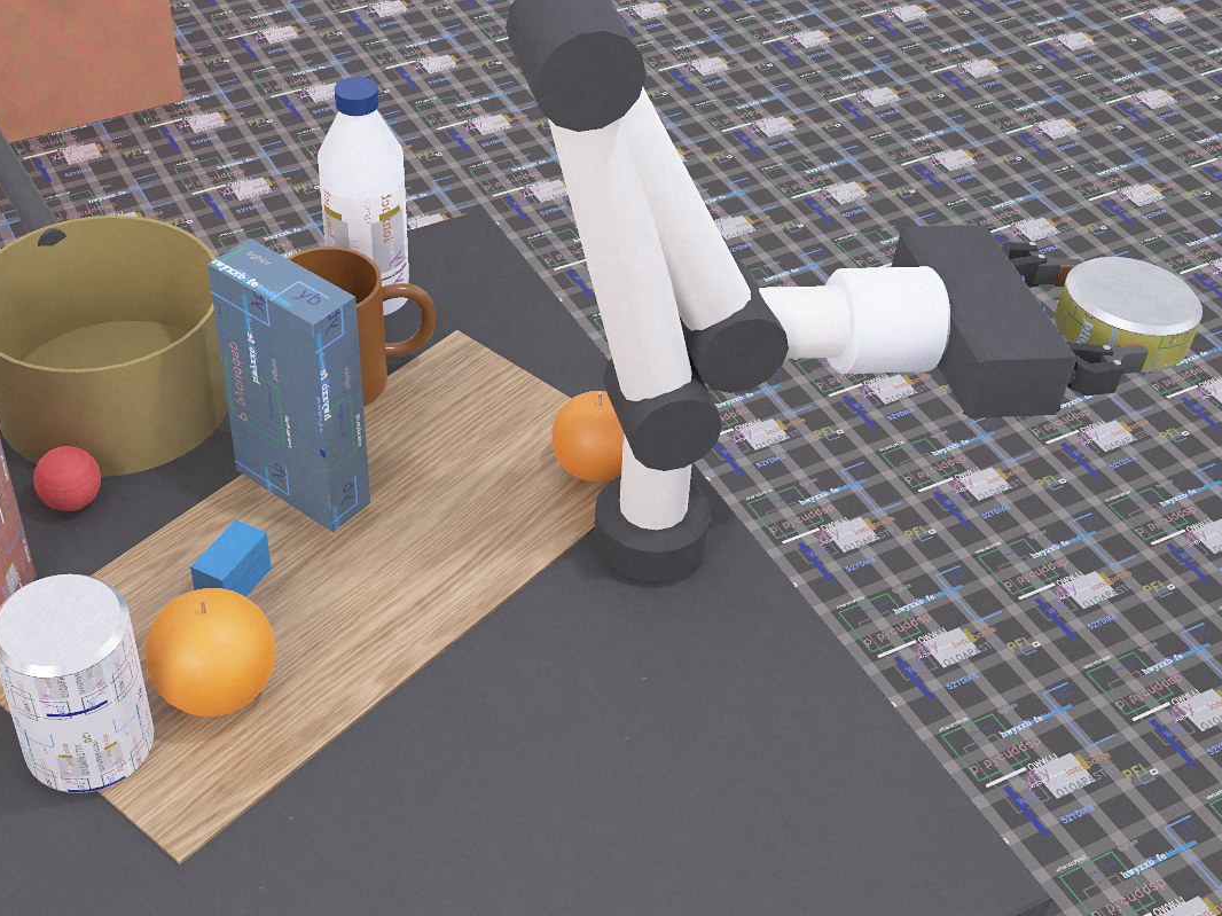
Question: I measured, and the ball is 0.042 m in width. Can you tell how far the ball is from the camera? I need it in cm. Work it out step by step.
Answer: Actual span = 4.2 cm (your figure)
Edge pixels: (33, 478), (100, 478)
Apparent span = 100 − 33 = 67 px
Focal length ≈ 1790 px
Distance = focal length × actual span / apparent span = 1790 × 4.2 / 67 = 112.2 cm
